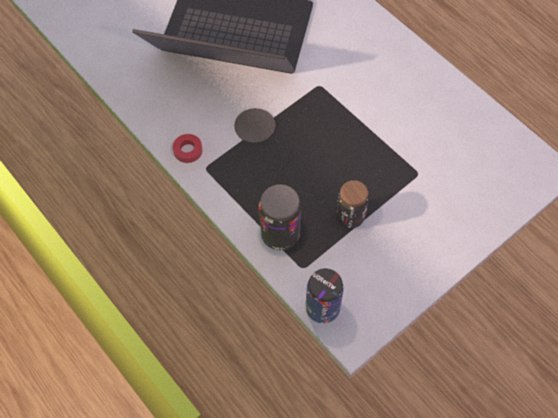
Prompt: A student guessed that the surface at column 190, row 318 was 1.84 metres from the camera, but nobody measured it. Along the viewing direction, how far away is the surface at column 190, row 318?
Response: It's 2.26 metres away.

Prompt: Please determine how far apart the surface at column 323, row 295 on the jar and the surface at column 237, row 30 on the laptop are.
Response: Close to 0.76 metres.

